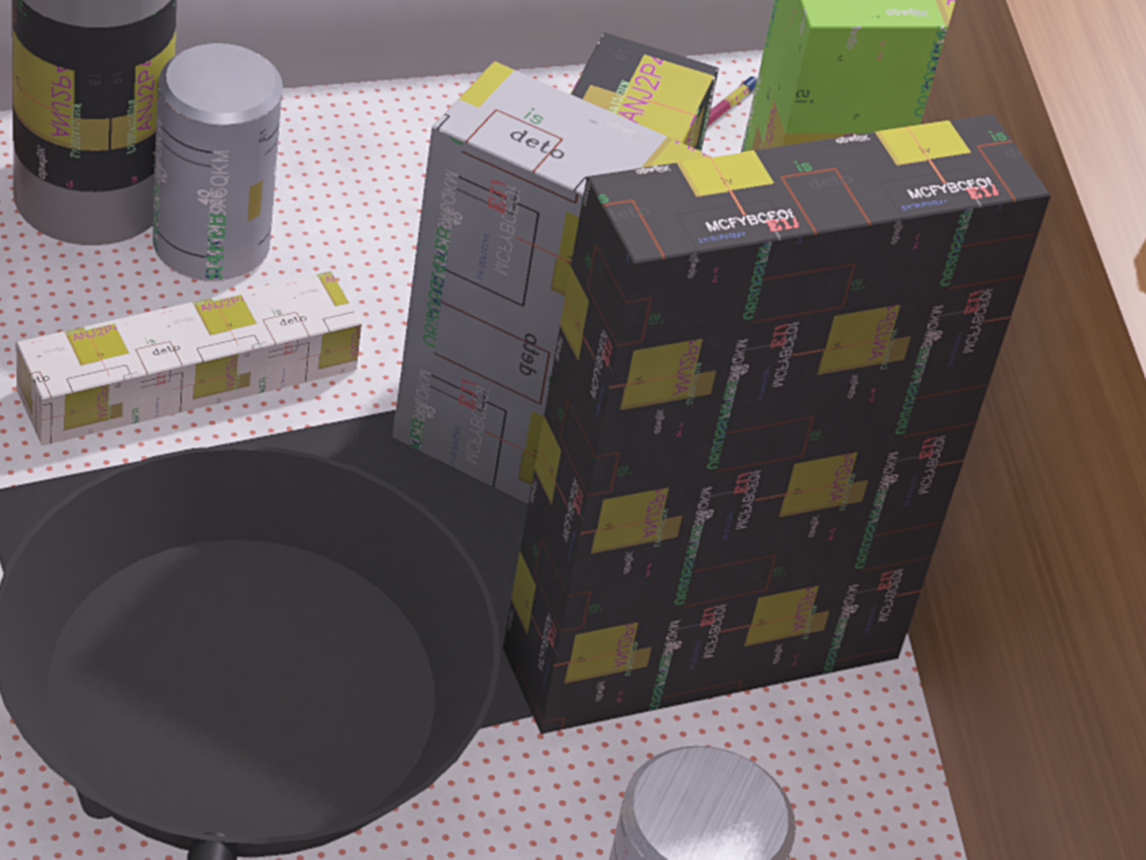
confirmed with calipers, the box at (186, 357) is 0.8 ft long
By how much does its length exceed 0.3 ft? 0.5 ft
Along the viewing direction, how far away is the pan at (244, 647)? 6.1 ft
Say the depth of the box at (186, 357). 6.5 ft
